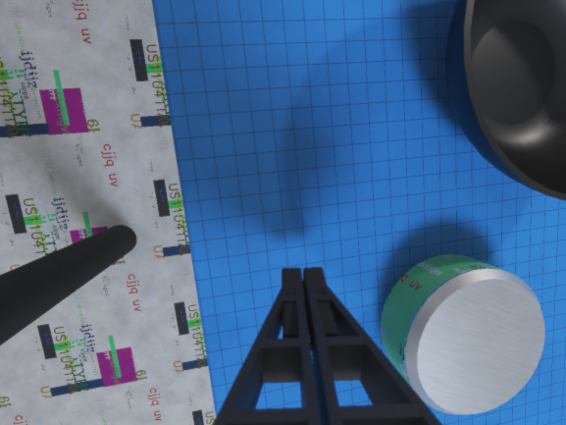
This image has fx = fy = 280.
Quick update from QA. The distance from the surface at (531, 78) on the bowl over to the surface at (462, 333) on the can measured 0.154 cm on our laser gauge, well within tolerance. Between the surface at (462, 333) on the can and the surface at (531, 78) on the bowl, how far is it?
That 0.154 cm doesn't fit this picture. I'd estimate 0.154 m.

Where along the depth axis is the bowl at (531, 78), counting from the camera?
0.164 m

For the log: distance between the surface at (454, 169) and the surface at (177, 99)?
0.164 m

